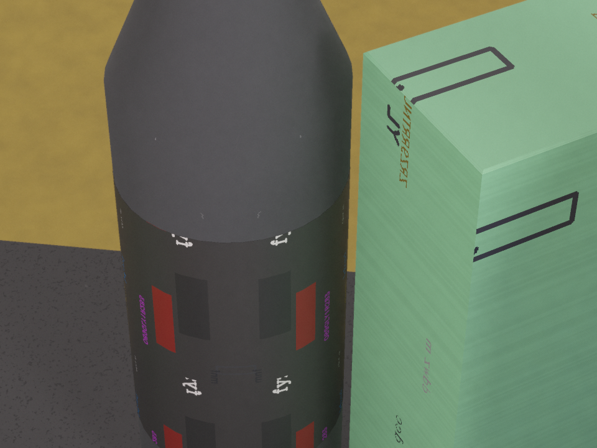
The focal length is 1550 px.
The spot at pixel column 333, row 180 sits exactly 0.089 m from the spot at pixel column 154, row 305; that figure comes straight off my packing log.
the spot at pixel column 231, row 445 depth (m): 0.643
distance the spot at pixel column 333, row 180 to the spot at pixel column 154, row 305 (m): 0.089
